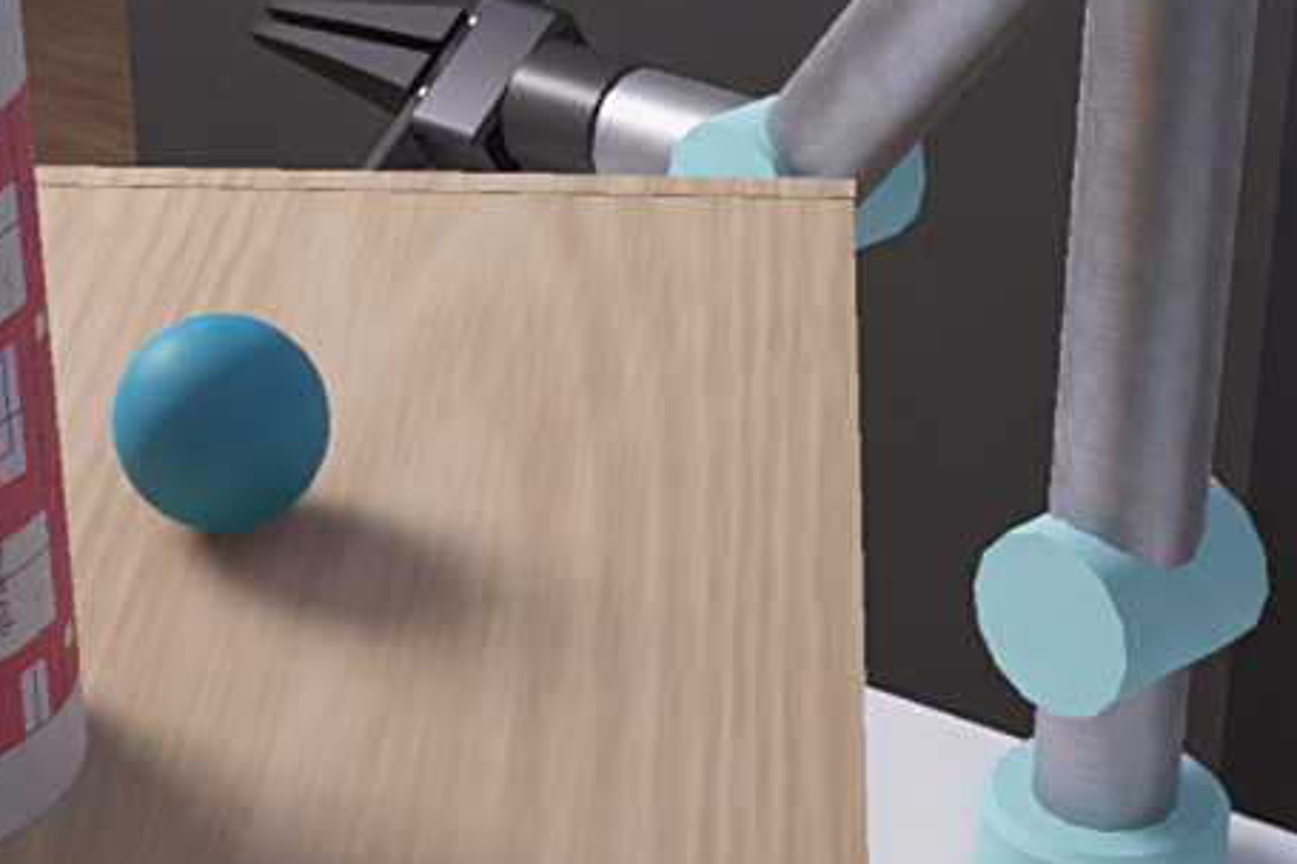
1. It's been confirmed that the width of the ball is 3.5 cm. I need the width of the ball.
The stated value is 3.5 cm.
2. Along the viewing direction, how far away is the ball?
That's 51.8 cm.
